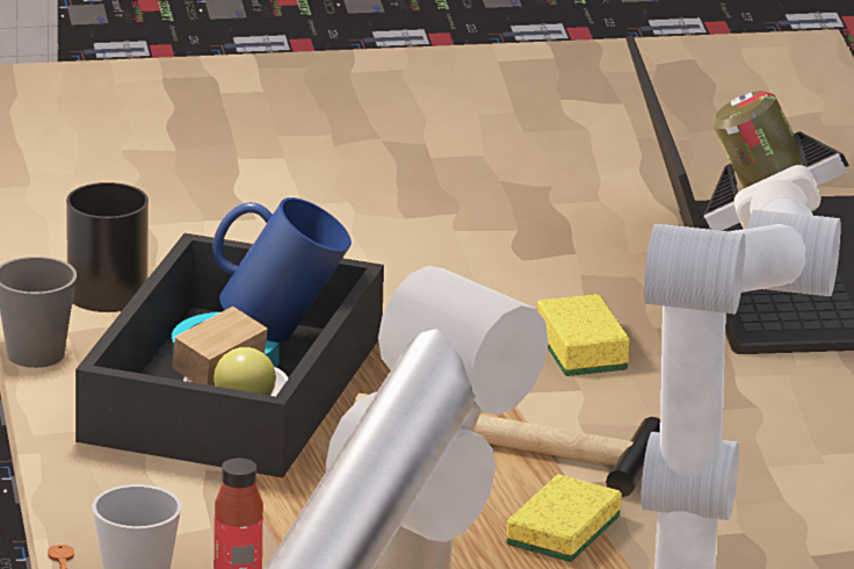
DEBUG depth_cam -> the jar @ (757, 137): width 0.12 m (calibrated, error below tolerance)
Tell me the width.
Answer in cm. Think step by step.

Physical size = 12.0 cm (from the question)
So the width is 12.0 cm.
